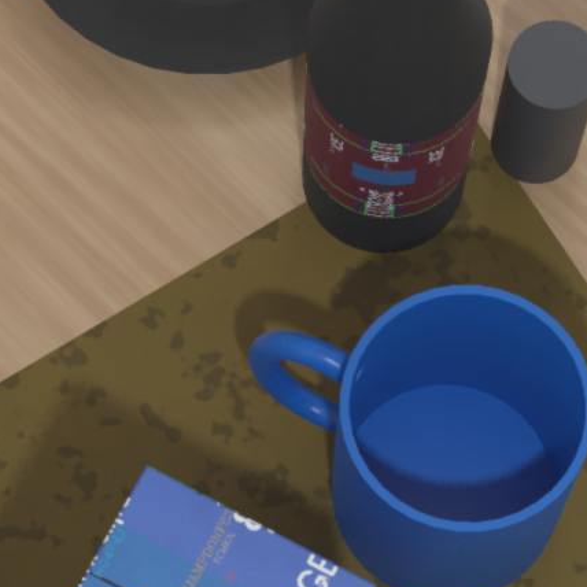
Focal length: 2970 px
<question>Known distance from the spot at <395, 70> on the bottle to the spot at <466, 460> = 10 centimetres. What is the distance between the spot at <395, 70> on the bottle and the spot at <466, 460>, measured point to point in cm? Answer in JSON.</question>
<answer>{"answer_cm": 10}</answer>
